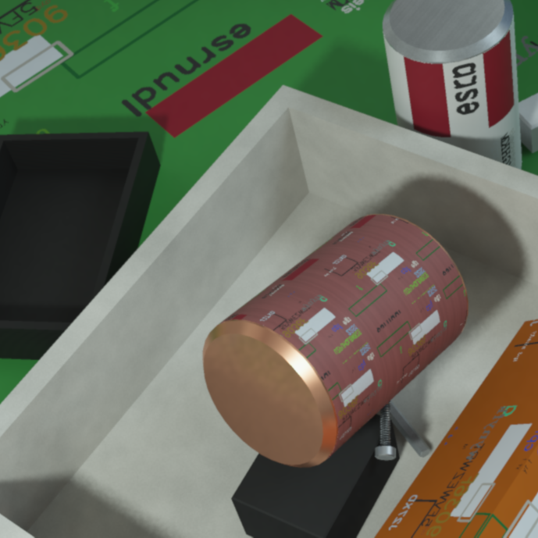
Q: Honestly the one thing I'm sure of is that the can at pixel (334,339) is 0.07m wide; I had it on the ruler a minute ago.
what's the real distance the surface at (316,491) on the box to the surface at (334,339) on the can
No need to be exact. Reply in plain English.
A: I get 0.09m.
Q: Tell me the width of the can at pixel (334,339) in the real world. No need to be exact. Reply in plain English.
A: 0.07m
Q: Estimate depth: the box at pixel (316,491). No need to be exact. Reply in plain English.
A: 0.58m from the camera.
